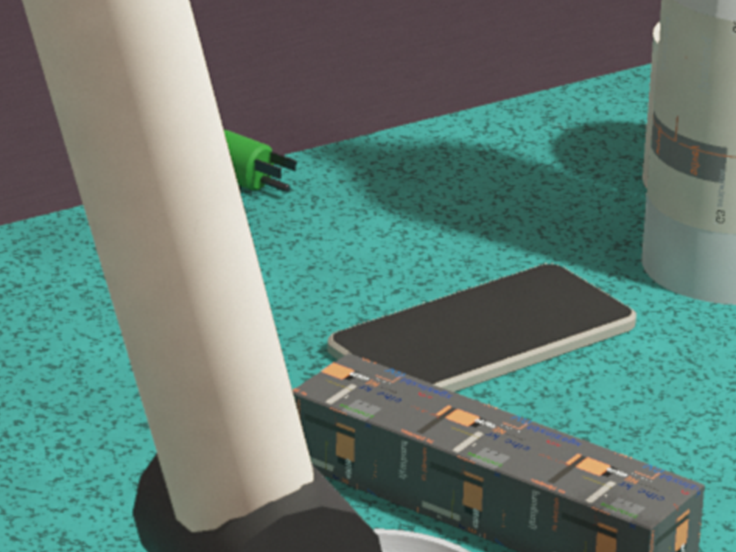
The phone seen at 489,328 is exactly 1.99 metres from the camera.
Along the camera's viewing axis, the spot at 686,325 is 2.02 metres out.
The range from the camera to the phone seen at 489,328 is 1.99 metres.
